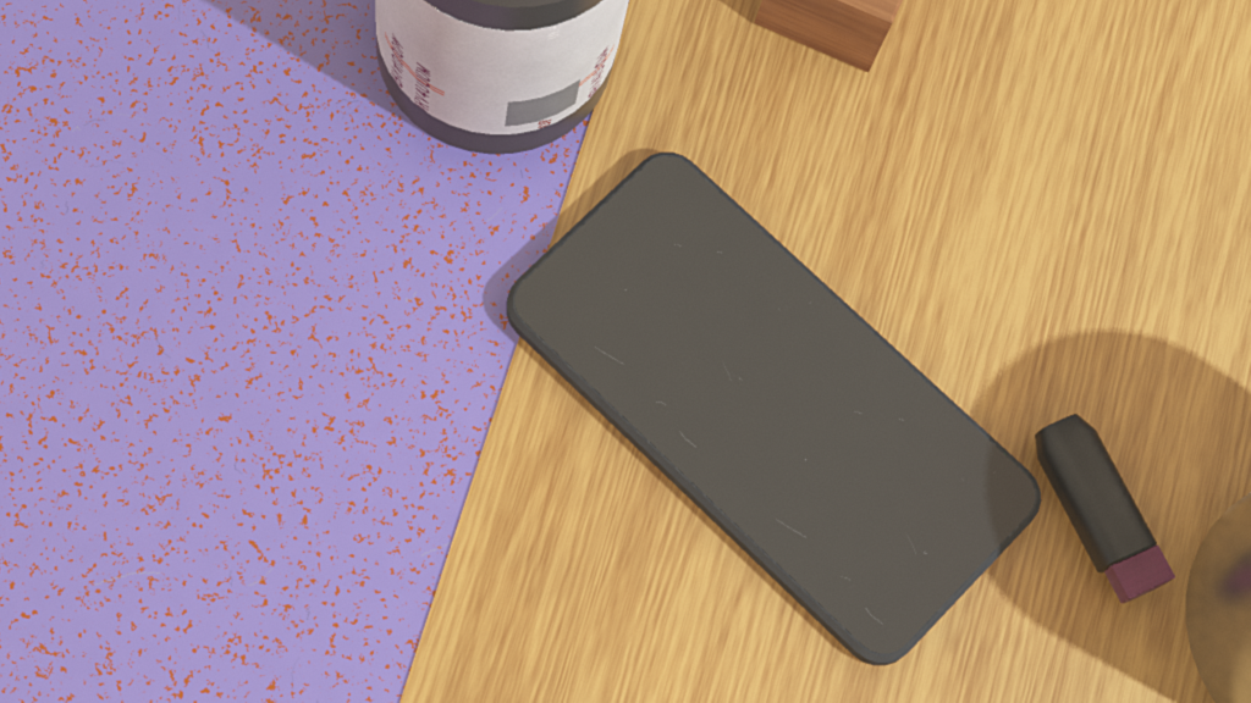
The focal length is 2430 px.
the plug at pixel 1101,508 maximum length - 5 centimeters
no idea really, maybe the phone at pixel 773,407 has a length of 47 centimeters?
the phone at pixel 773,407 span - 14.1 centimeters
